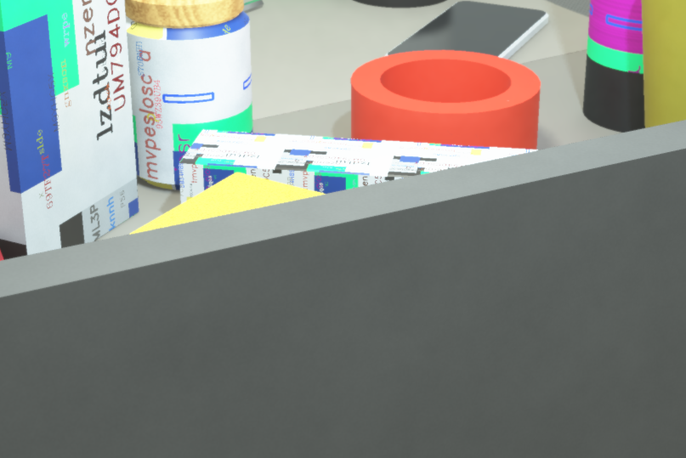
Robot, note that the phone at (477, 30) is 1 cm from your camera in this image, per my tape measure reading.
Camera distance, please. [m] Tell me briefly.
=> That 1 cm doesn't fit this picture. I'd estimate 1.014 m.
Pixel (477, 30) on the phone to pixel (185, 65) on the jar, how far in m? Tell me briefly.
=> Straight line: 0.337 m.
